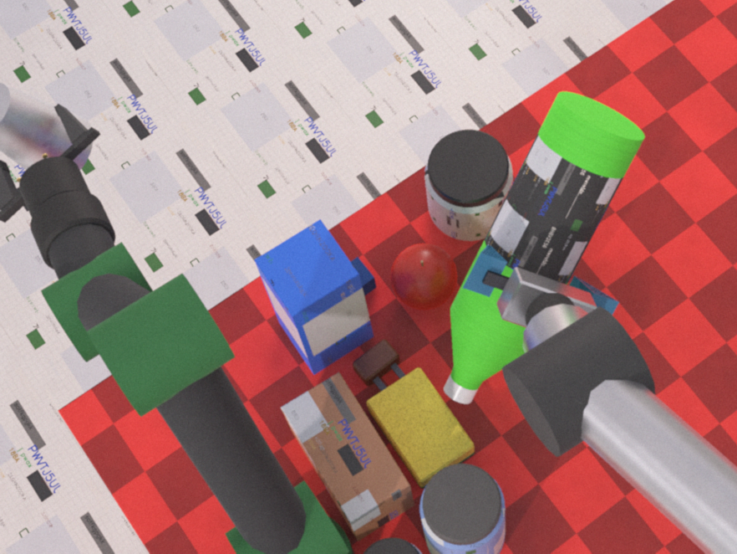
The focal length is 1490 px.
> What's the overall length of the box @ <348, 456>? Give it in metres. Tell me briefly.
The span of the box @ <348, 456> along its longest direction is 0.14m.
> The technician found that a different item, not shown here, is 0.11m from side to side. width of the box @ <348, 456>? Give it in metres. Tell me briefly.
The width across the box @ <348, 456> works out to 0.06m.
